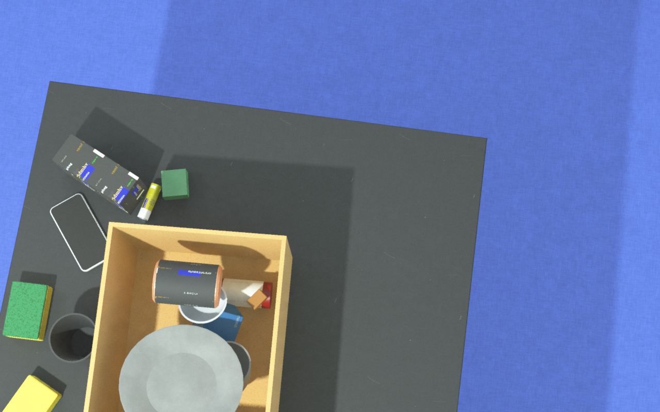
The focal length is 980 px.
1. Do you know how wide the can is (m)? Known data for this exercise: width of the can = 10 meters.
About 0.07 meters, going by the photo. Is 10 meters a typo?
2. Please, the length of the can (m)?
0.11 meters
